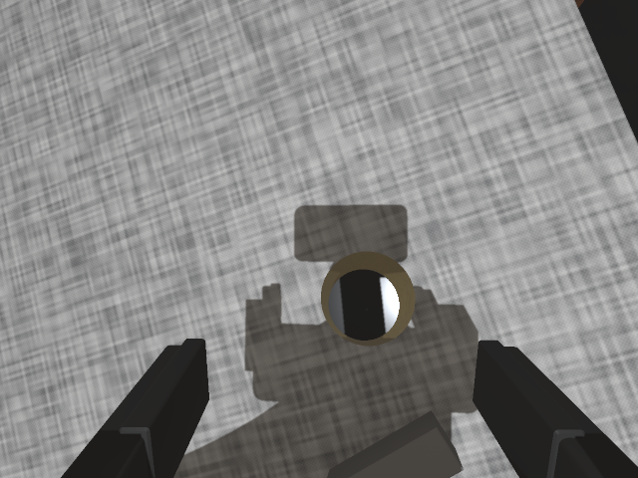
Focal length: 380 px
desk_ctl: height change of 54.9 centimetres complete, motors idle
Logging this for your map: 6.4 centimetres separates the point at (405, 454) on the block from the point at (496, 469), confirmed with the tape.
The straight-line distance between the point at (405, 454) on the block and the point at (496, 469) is 6.4 centimetres.
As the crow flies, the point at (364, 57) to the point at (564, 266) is 18.8 centimetres.
